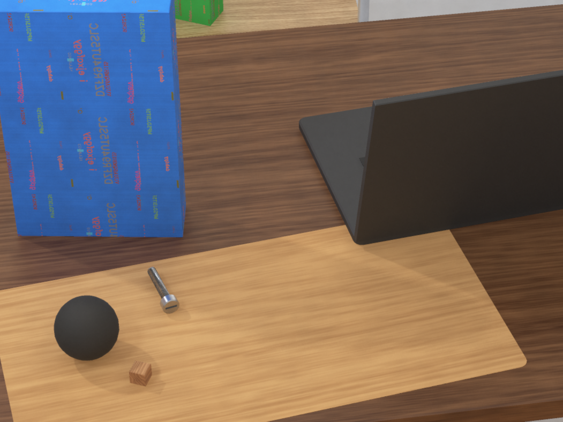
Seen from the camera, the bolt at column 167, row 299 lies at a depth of 1.62 m.
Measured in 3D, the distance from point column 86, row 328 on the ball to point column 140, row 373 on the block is 0.07 m.
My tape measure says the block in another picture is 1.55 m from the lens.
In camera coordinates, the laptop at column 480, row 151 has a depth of 1.65 m.
